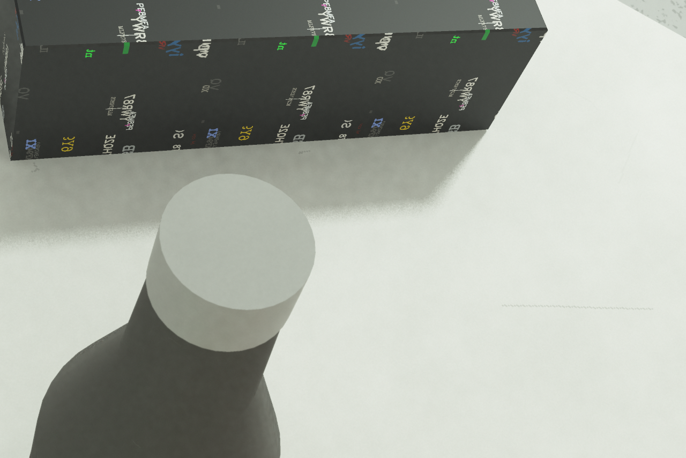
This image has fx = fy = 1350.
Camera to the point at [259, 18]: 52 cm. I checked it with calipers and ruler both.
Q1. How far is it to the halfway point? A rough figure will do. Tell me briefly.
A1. That would be 26 cm.

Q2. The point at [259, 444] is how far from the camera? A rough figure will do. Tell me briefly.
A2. That's 32 cm.

